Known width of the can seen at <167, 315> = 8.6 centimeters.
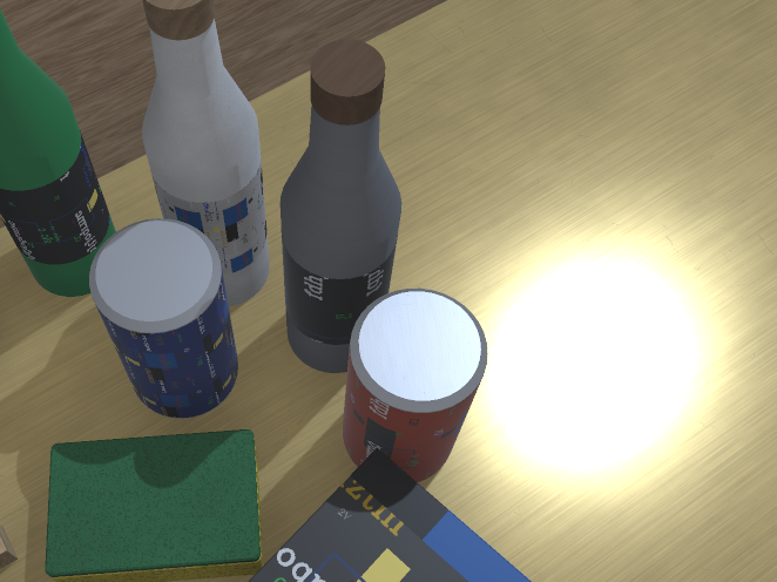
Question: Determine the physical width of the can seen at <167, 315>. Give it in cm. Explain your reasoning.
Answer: Actual size = 8.6 cm (given)
No estimate is needed, so the answer is 8.6 cm.
